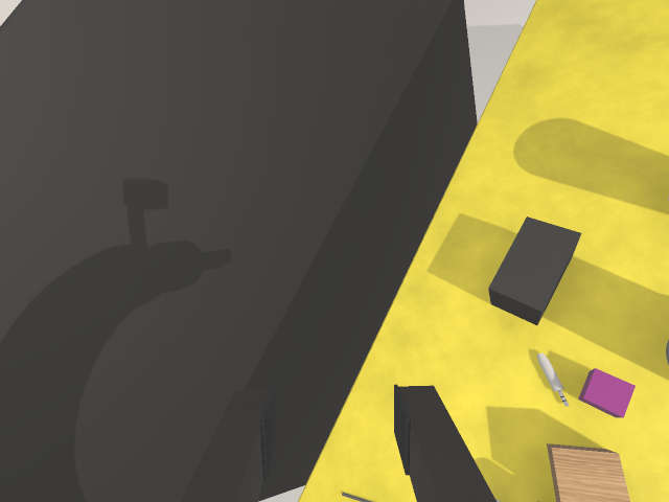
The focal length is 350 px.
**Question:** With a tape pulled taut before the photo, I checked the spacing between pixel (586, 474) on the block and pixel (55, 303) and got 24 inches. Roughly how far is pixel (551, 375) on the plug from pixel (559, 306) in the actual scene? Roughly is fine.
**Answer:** 3 inches

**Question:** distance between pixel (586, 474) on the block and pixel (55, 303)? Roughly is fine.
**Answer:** Based on your figure, 24 inches.

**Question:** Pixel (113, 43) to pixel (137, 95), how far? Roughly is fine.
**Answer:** Straight line: 2 inches.

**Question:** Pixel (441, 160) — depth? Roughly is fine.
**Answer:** The depth is 53 inches.

